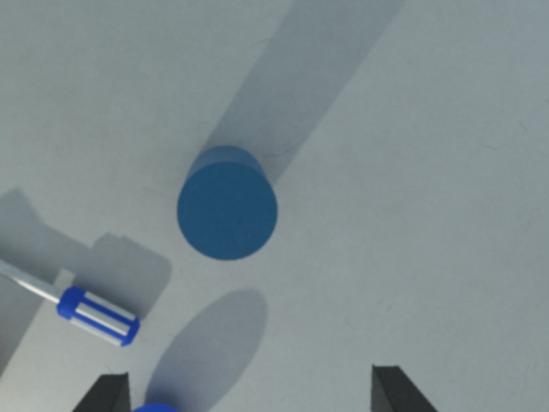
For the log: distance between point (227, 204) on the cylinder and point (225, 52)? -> I'd say 96 mm.
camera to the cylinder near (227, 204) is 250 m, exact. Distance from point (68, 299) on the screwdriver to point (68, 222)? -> ~41 mm
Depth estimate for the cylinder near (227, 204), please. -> Roughly 249 mm. The 250 m figure must have the wrong number or unit.
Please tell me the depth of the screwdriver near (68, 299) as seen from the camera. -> The camera is 307 mm from the screwdriver near (68, 299).
